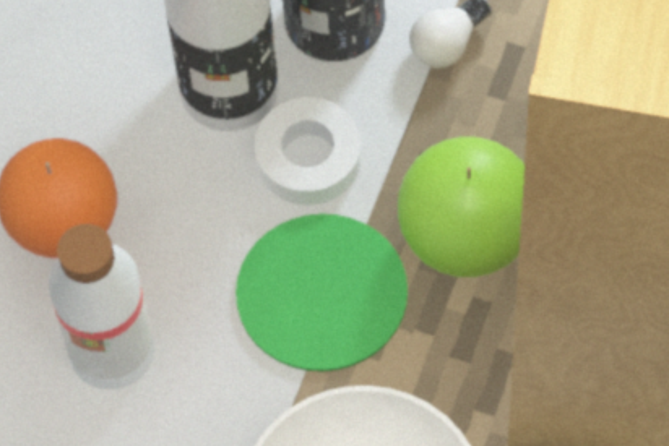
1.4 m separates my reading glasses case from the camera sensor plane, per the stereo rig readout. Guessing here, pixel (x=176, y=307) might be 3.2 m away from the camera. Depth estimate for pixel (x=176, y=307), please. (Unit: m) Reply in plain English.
Depth: 1.6 m.
